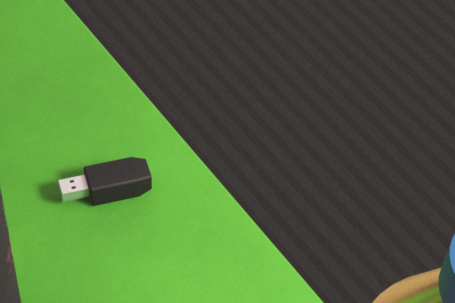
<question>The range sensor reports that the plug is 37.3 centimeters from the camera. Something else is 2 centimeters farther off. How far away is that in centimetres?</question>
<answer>39.3</answer>
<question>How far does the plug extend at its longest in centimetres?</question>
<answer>3.2</answer>
